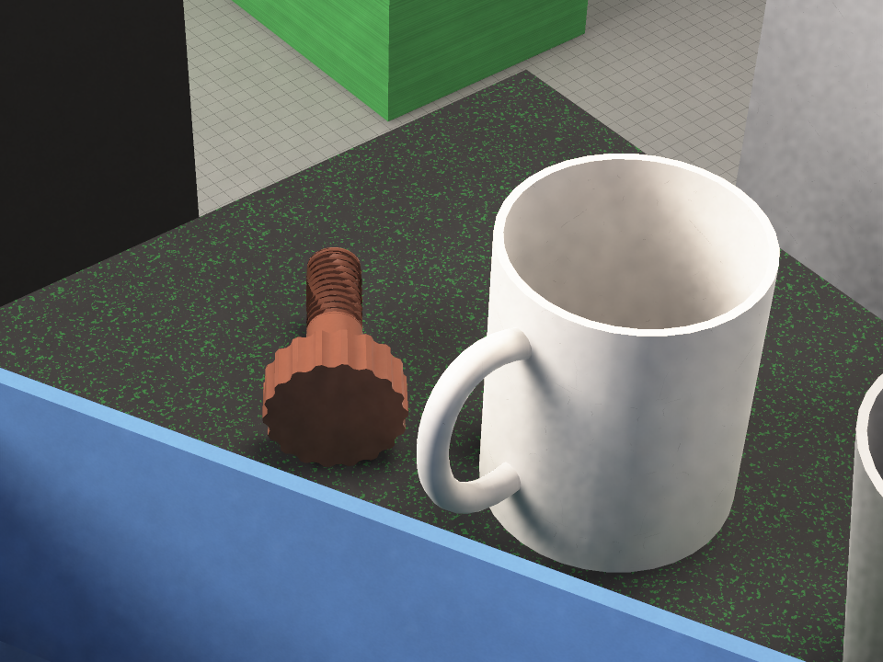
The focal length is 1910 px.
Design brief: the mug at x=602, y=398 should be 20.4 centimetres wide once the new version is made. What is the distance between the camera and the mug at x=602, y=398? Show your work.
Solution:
Actual size: about 8.7 cm
Opposite edges: (489, 312), (750, 410)
Size in pixels = sqrt((750 - 489)^2 + (410 - 312)^2) = 279 px
Distance from the camera = focal length * actual size / size in pixels = 1910 * 8.7 / 279 = 59.6 cm
